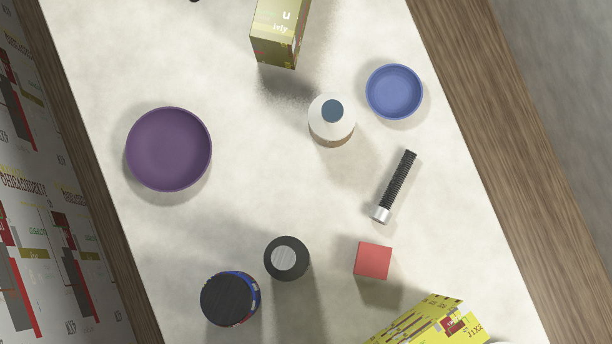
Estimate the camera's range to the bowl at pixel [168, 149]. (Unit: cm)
approx. 132.2 centimeters
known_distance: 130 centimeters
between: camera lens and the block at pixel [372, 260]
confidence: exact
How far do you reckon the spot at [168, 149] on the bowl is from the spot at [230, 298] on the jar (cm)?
approx. 28.1 centimeters
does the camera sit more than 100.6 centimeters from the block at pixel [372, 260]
yes
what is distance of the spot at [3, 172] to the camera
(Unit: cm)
approx. 155 centimeters
